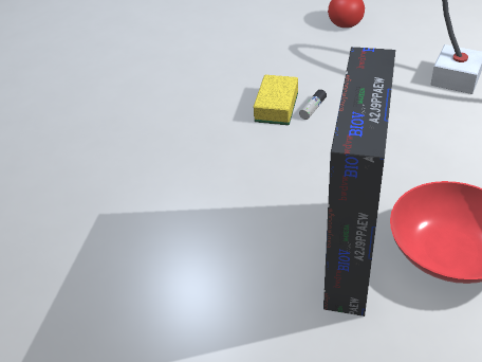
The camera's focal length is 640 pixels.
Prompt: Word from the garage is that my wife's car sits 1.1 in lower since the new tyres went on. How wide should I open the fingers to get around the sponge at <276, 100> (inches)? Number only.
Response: 2.8

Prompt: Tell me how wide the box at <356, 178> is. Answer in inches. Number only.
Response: 2.1

